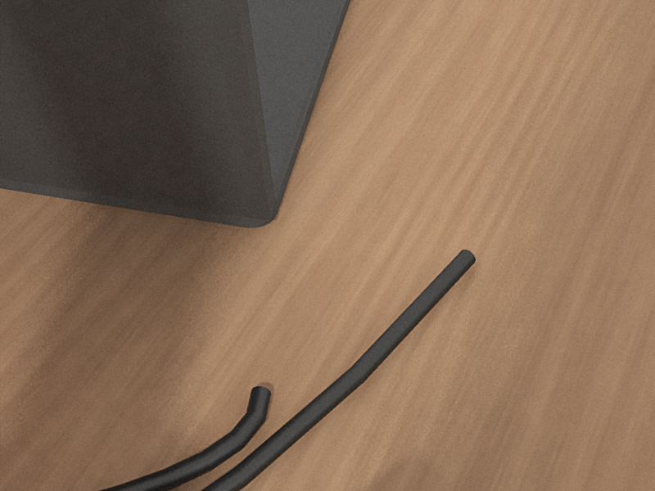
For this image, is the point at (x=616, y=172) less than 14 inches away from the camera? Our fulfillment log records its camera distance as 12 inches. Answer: Yes.
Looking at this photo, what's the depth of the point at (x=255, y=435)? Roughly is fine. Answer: 9 inches.
